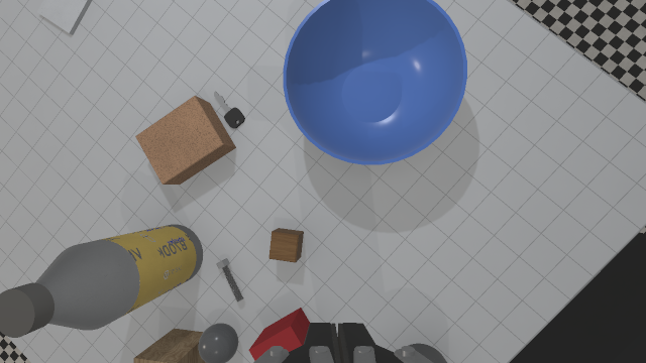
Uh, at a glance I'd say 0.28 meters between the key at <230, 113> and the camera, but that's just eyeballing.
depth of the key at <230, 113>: 0.37 meters
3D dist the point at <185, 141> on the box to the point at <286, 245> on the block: 0.15 meters
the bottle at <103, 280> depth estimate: 0.25 meters
